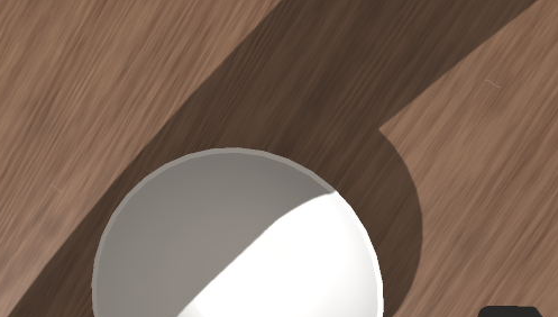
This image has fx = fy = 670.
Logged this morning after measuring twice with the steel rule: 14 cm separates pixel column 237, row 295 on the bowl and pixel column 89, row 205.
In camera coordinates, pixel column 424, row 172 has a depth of 50.2 cm.
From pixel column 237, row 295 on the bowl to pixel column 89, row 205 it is 14 cm.
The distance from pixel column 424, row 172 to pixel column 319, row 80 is 10.3 cm.
